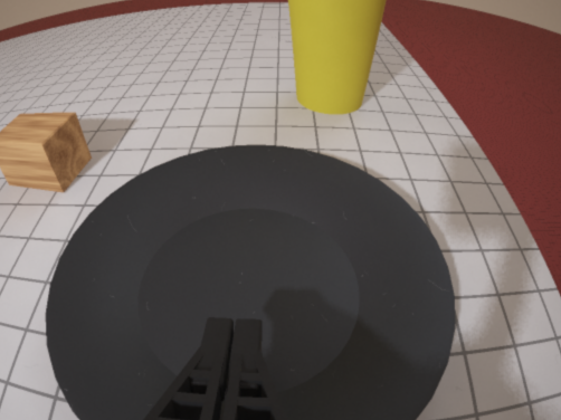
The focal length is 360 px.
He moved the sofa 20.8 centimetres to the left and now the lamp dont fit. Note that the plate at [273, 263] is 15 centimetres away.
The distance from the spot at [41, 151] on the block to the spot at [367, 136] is 19.8 centimetres.
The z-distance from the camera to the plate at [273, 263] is 15 centimetres.
